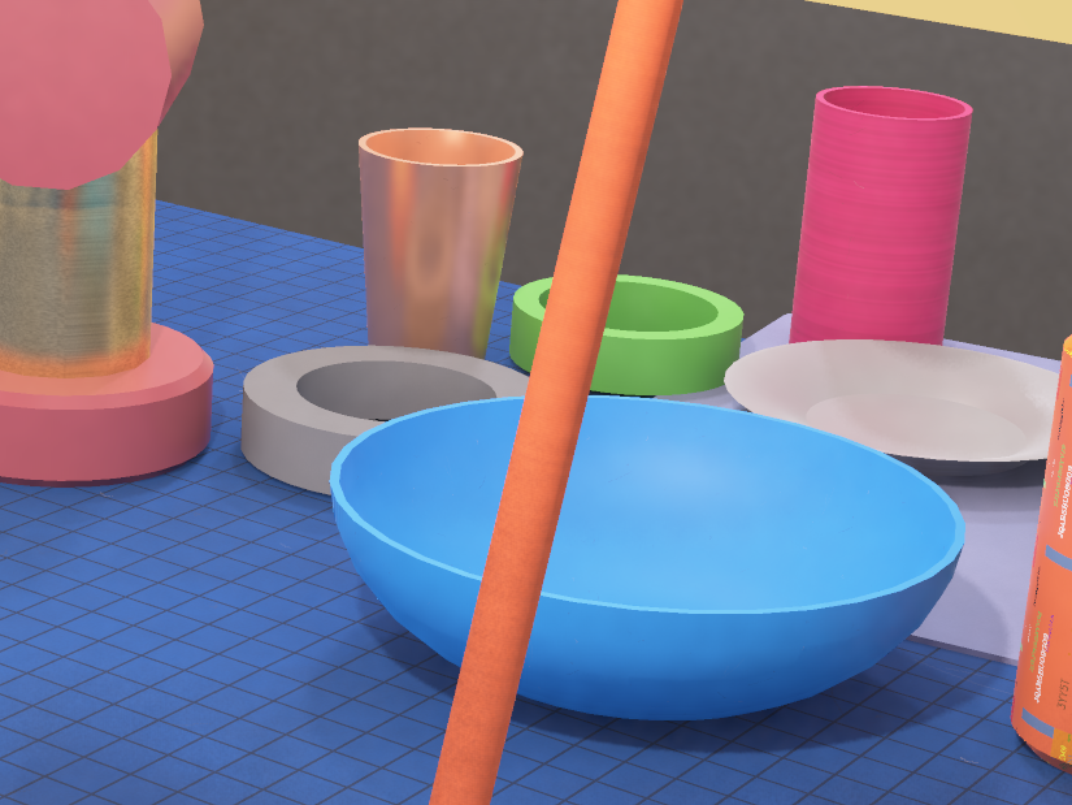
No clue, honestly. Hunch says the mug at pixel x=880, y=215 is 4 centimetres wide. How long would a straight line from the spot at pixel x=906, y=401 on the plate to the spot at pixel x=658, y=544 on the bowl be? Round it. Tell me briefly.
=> 24 centimetres or so.
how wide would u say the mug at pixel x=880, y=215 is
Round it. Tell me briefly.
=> Close to 6 centimetres.
